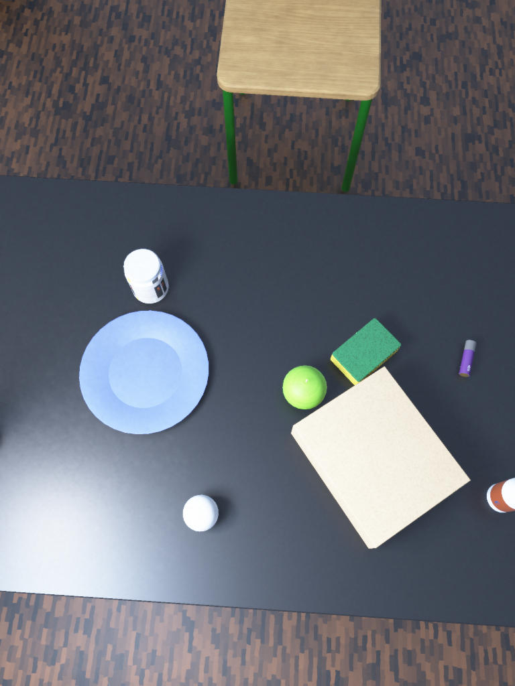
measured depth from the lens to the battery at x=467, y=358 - 106.9 cm.
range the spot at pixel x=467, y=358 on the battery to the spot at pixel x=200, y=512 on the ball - 53.5 cm.
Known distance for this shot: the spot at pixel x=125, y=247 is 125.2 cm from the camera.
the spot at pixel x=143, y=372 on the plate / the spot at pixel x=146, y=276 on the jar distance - 18.5 cm.
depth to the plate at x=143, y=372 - 115.7 cm.
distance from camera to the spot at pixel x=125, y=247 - 125.2 cm.
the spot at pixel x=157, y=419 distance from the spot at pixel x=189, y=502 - 17.1 cm.
